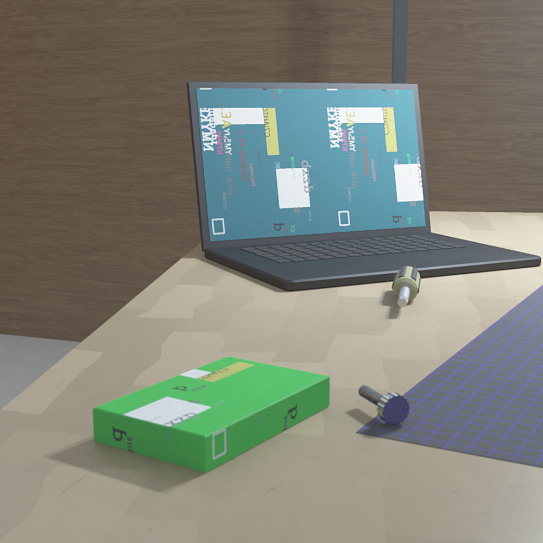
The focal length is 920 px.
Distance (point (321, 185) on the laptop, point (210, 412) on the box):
729 mm
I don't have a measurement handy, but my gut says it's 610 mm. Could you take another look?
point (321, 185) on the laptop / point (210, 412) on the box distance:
729 mm
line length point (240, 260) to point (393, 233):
293 mm
